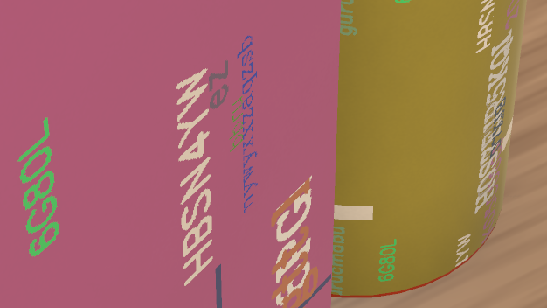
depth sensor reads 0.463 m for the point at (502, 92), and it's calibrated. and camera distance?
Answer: 0.463 m
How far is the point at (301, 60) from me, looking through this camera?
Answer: 0.382 m
